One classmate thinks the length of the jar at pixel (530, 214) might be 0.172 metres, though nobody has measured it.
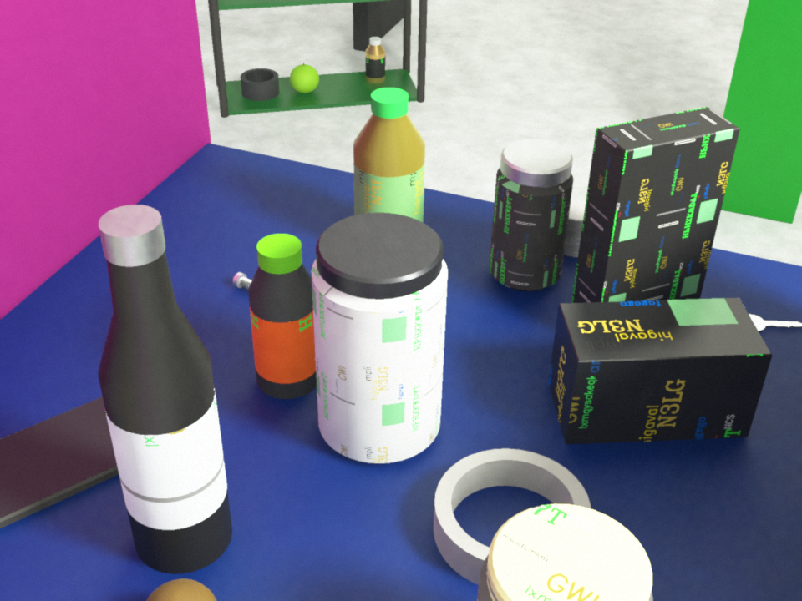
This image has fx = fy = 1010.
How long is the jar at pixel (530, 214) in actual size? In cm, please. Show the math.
Distance ~ 82.2 cm
Opposite edges: (522, 291), (539, 140)
Span in the image = sqrt((539 - 522)**2 + (291 - 140)**2) = 152 px
True span = distance * span in the image / focal length = 82.2 * 152 / 1010 = 12.4 cm
